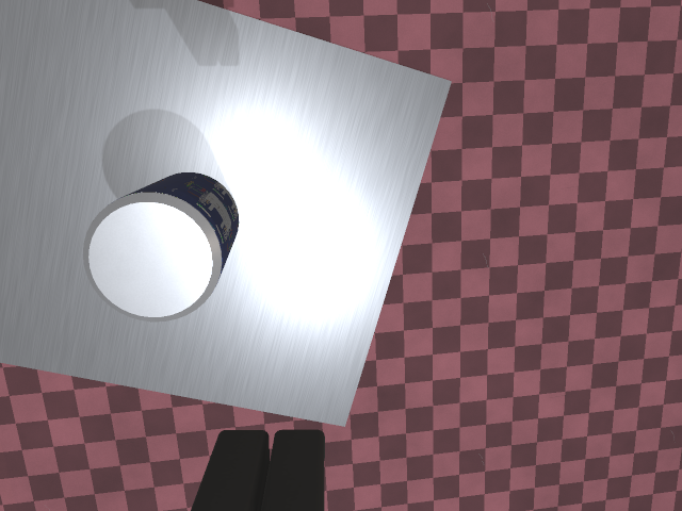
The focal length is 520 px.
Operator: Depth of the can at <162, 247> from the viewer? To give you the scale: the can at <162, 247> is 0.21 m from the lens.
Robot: The can at <162, 247> is at a depth of 0.21 m.
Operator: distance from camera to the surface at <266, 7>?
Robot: The camera is separated from the surface at <266, 7> by 0.288 m.
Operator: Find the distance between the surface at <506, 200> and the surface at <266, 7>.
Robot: The direct distance between the surface at <506, 200> and the surface at <266, 7> works out to 0.185 m.
